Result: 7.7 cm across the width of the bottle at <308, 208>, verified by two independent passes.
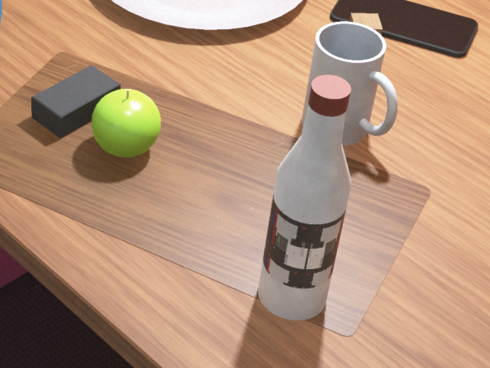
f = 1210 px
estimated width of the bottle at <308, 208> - 7.7 cm.
